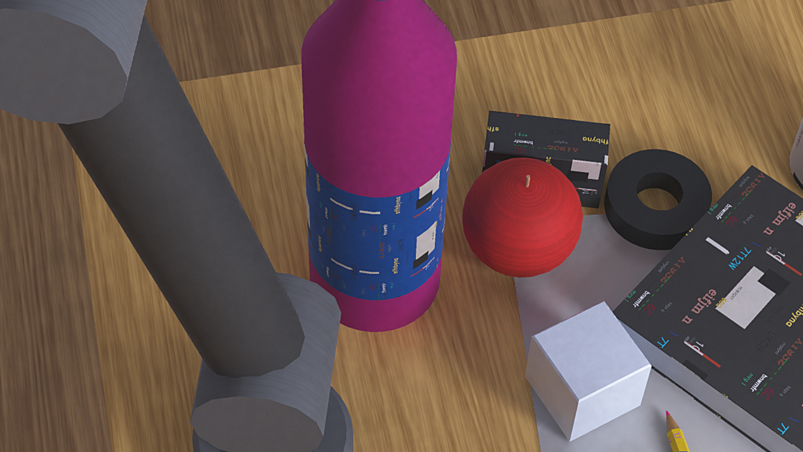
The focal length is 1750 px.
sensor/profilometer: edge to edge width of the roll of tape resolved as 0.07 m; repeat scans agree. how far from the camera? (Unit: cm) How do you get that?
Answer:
Physical span = 7.0 cm, as given
Endpoints: (618, 162), (690, 230)
Apparent span = sqrt((690 - 618)^2 + (230 - 162)^2) = 99 px
Depth = focal length * physical span / apparent span = 1750 * 7.0 / 99 = 123.7 cm
